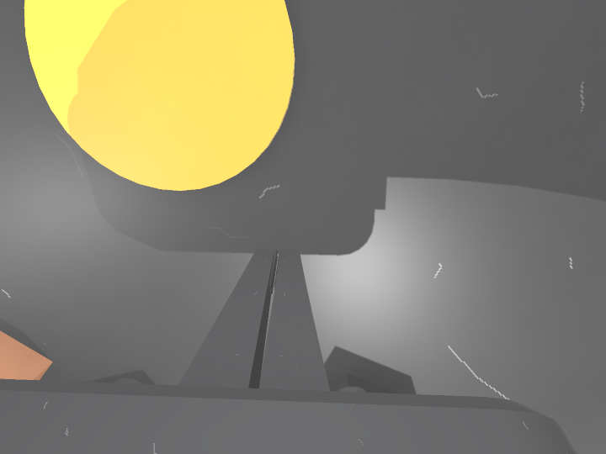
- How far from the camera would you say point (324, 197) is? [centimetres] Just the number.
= 11.5
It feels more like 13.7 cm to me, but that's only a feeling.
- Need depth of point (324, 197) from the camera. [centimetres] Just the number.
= 11.5
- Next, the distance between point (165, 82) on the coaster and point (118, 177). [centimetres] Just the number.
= 4.2
